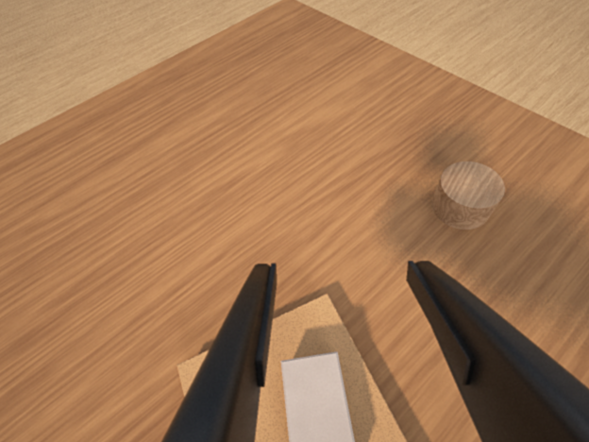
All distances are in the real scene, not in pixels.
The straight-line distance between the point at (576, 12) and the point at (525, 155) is 224cm.
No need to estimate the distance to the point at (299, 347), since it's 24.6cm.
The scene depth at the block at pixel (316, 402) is 19.4cm.
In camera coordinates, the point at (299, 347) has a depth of 24.6cm.
